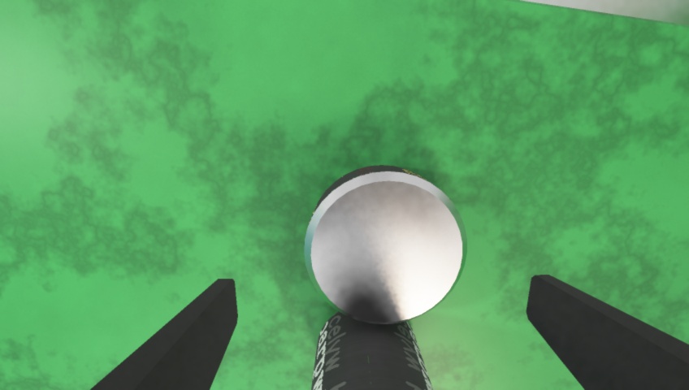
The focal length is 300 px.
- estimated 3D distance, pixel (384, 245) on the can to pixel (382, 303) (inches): 1.3
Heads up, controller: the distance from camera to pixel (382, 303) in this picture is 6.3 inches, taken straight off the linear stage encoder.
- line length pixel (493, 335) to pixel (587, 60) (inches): 6.9
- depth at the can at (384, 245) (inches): 6
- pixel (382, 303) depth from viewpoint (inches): 6.3
